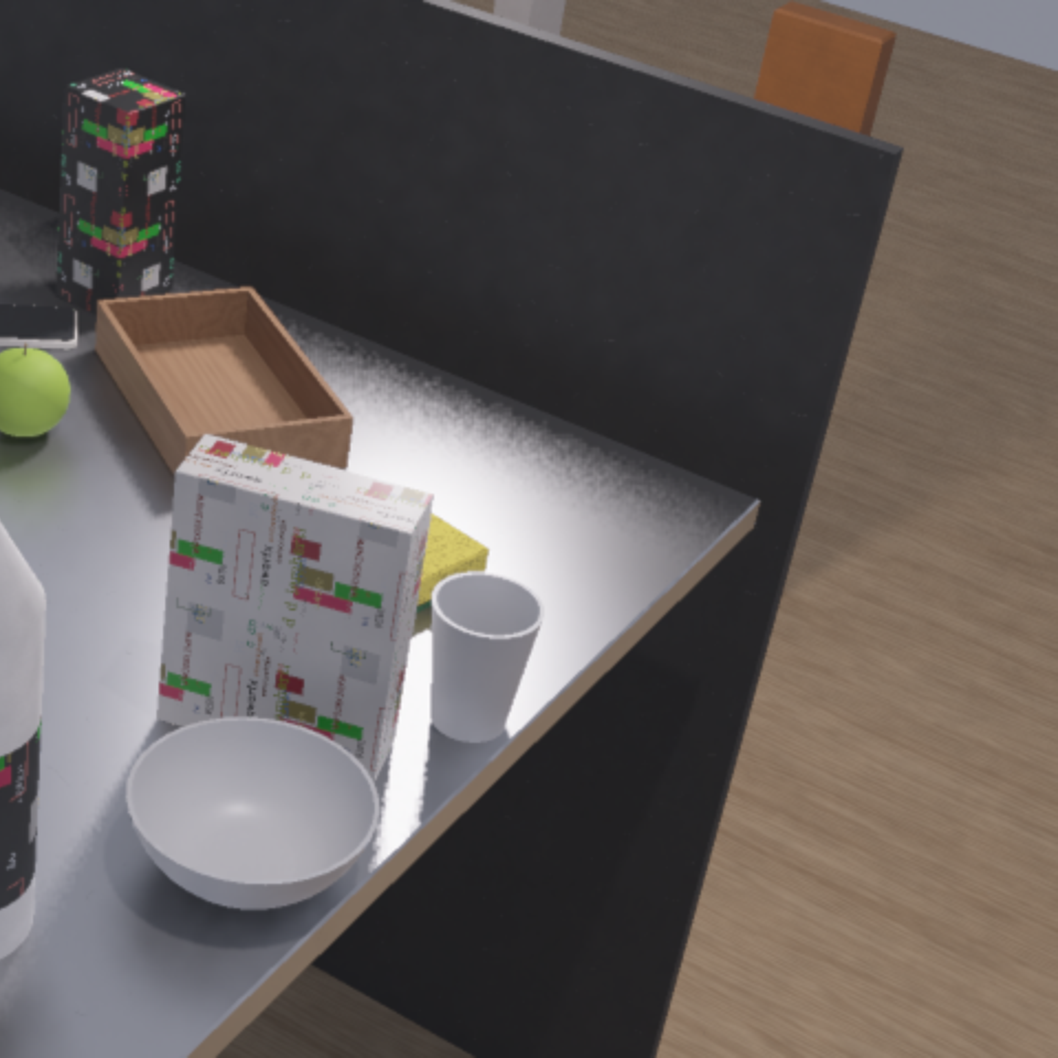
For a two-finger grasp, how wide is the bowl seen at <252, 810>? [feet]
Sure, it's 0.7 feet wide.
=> 0.7 feet
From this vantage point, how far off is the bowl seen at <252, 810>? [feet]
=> Approx. 6.2 feet
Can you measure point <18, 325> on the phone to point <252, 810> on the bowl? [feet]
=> Approx. 3.1 feet
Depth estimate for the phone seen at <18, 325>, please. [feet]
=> Approx. 8.5 feet
